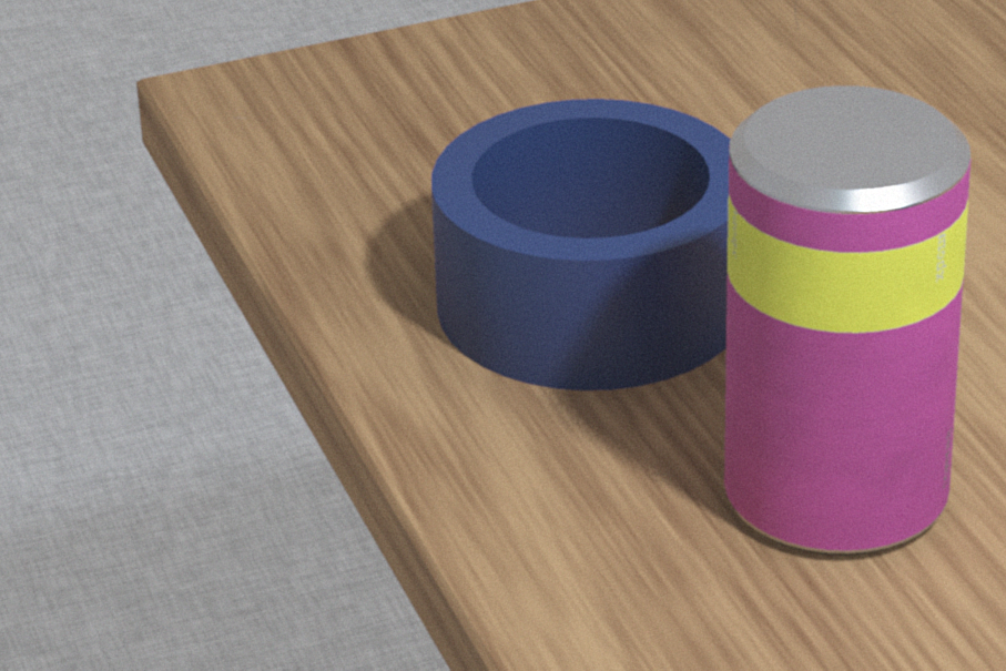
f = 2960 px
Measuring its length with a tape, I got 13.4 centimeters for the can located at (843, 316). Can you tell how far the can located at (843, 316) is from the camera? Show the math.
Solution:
True span = 13.4 cm (as stated)
Edges: (843, 555), (850, 86)
Apparent span = √((850 - 843)² + (555 - 86)²) = 469 px
Distance = focal length × true span / apparent span = 2960 × 13.4 / 469 = 84.6 cm
